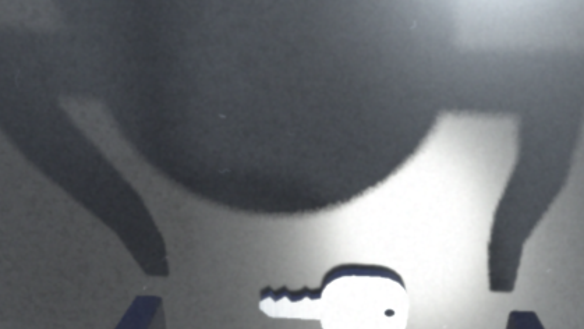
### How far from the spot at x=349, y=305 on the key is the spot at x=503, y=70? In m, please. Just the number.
0.082

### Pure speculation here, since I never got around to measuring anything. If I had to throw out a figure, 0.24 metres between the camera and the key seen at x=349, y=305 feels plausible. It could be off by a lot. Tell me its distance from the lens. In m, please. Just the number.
0.157

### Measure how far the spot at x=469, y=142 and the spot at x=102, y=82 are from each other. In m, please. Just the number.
0.097

